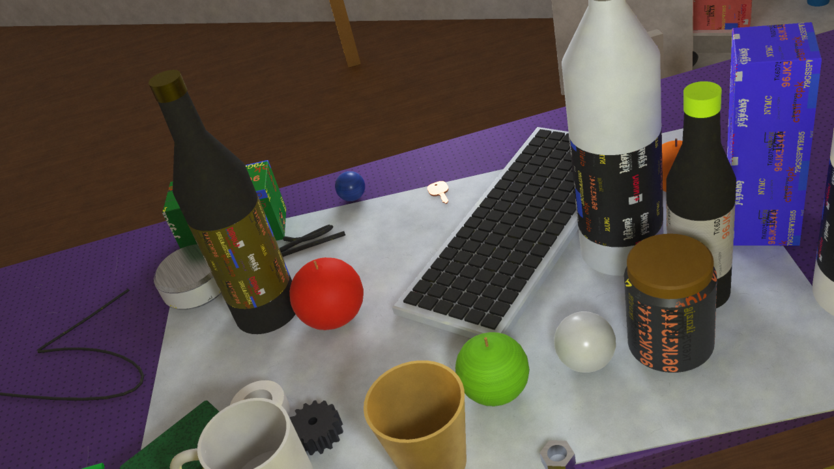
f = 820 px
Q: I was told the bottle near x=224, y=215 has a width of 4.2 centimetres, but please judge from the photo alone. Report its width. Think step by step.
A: Depth ~ 81.5 cm
Edges: (184, 216), (253, 184)
Size in the image = sqrt((253 - 184)**2 + (216 - 184)**2) = 76 px
Actual size = depth * size in the image / focal length = 81.5 * 76 / 820 = 7.6 cm
